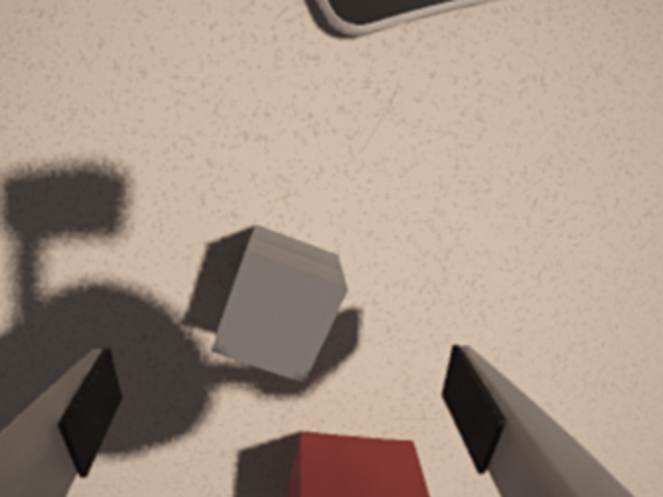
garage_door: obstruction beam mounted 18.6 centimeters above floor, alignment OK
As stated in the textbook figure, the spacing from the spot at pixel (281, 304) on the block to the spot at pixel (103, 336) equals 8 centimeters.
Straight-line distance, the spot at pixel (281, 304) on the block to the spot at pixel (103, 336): 8 centimeters.
